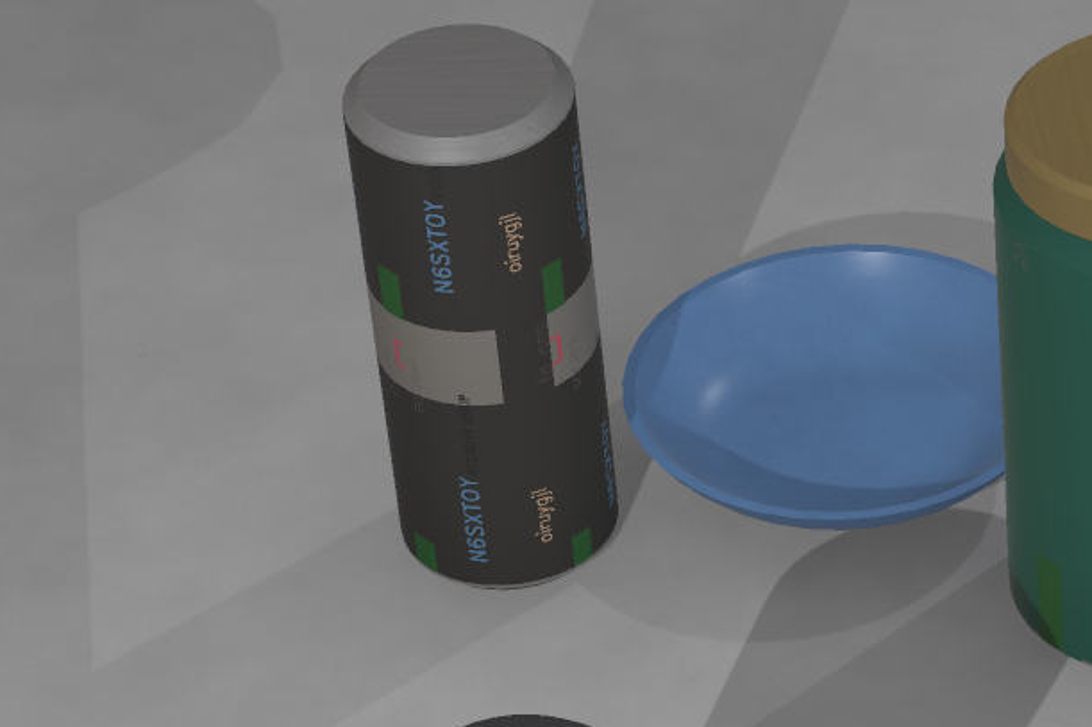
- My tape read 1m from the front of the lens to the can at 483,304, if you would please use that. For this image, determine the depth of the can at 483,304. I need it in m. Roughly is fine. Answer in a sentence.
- The camera is 1m from the can at 483,304.
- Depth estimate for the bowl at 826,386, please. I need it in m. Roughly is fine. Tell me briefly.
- Depth: 1.1m.
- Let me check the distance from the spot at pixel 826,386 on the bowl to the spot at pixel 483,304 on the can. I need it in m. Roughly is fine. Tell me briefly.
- Straight line: 0.1m.
